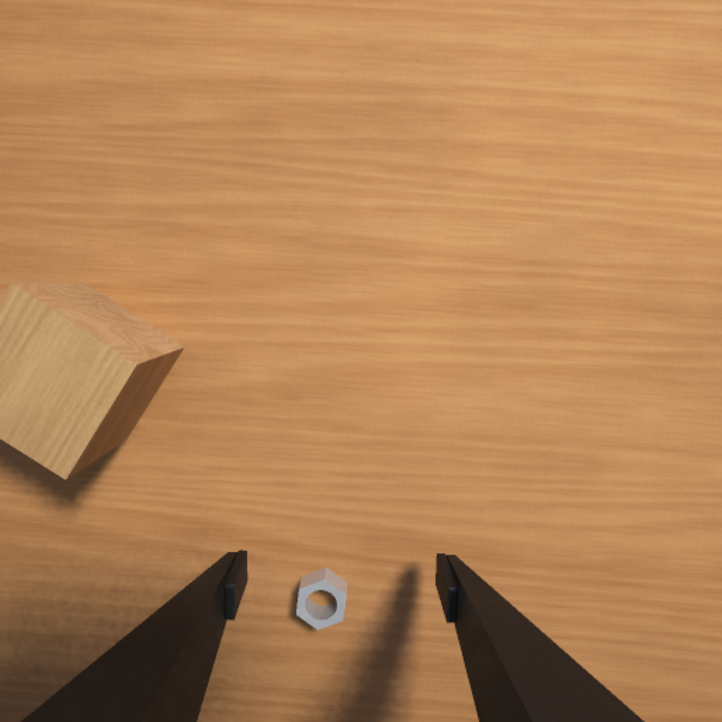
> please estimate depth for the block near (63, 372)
About 12 cm.
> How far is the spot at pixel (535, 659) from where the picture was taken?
About 9 cm.
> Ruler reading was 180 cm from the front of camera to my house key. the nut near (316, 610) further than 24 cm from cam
No.
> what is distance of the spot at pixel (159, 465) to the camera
About 15 cm.
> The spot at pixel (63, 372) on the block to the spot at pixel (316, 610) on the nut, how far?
About 9 cm.
